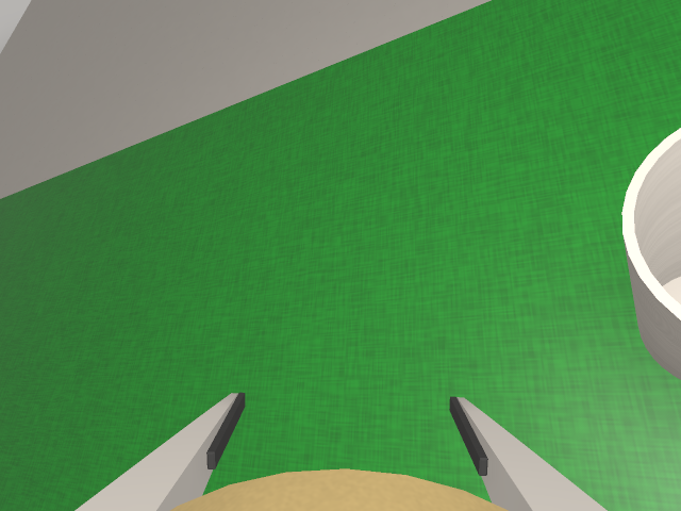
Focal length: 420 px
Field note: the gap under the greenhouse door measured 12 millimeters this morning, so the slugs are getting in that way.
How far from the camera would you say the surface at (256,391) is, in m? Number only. 0.295
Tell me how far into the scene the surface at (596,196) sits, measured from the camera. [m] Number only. 0.24
